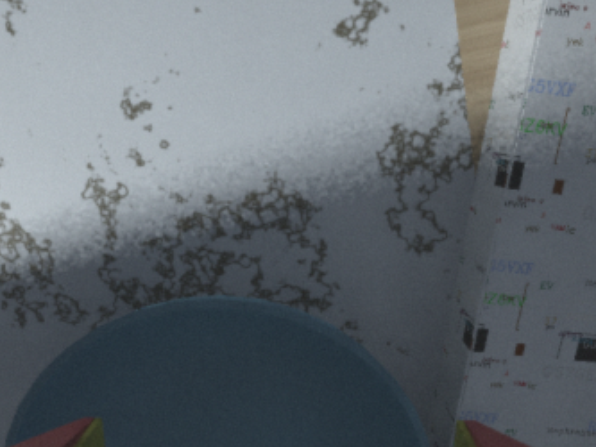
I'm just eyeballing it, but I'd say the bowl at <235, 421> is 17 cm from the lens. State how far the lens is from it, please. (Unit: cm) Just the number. 21.1
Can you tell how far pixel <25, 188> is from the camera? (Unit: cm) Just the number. 19.6
